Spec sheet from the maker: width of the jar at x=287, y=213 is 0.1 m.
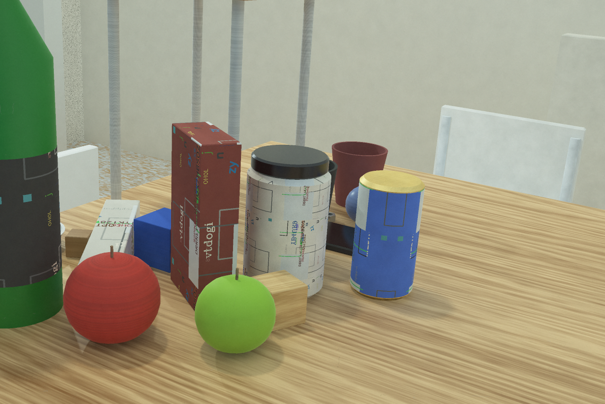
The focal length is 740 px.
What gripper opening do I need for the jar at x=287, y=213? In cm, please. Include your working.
Physical size = 10.0 cm (as stated)
No estimate is needed, so the answer is 10.0 cm.
